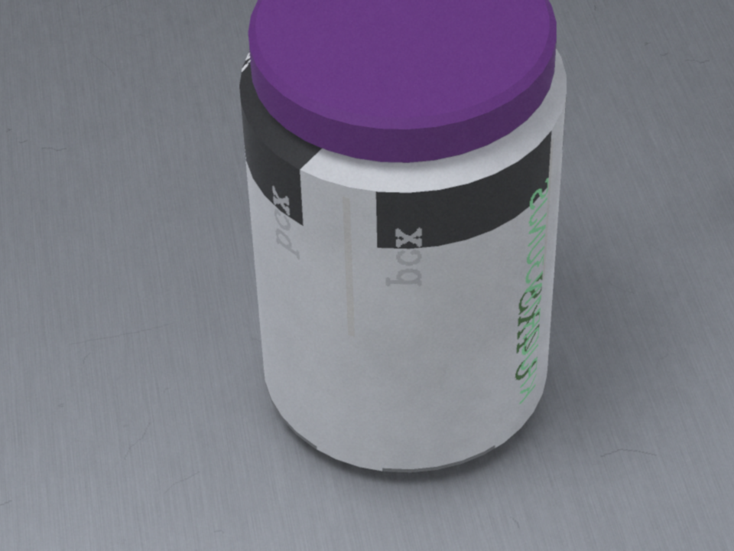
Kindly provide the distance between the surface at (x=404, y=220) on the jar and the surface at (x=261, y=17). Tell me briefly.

Around 6.6 cm.

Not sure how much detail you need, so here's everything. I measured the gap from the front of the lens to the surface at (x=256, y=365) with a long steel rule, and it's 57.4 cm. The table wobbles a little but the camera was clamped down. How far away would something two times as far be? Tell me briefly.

Going by the figure you gave, it's 114.8 cm.

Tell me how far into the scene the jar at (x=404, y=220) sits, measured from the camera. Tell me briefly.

The depth is 46.8 cm.

